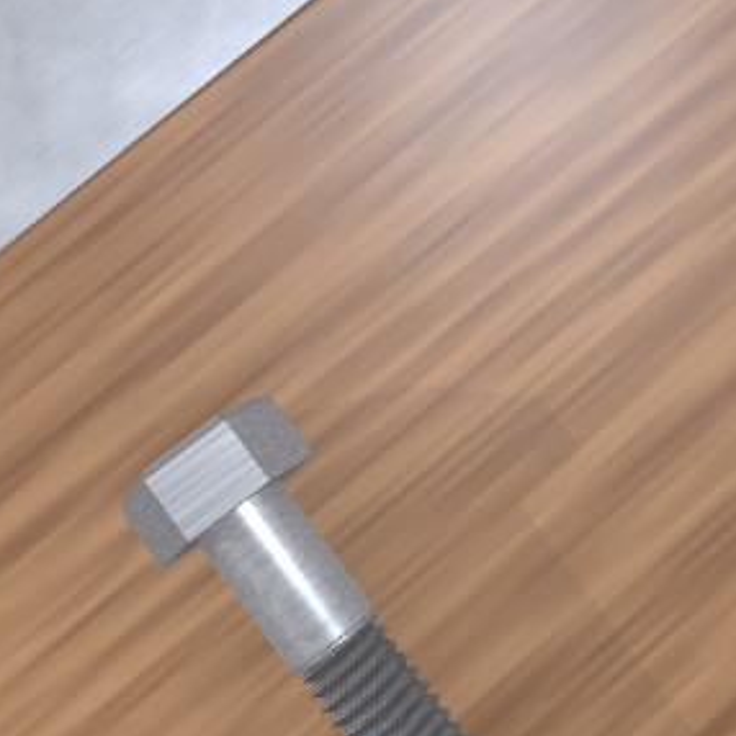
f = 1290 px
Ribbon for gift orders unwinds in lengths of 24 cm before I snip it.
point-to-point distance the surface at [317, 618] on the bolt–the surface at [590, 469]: 7 cm
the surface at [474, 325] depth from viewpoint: 27 cm
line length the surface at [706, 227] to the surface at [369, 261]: 7 cm
